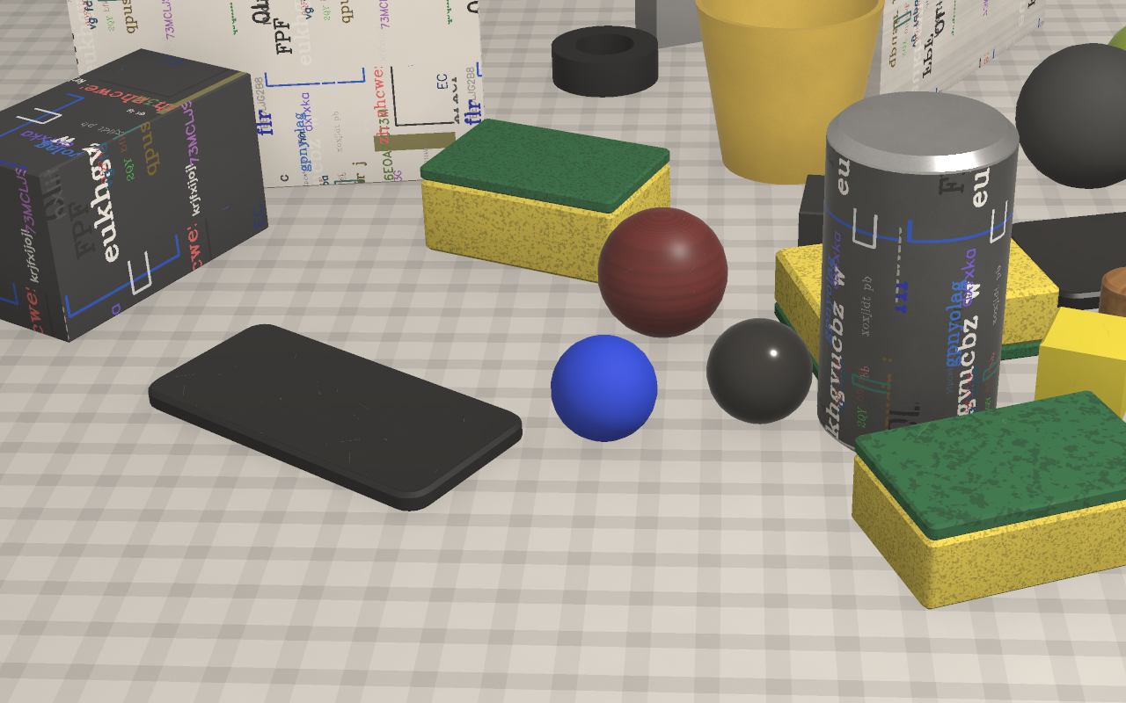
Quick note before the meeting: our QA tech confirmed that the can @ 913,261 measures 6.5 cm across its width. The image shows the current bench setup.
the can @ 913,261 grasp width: 6.5 cm
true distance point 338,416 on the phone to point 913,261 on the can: 22.4 cm
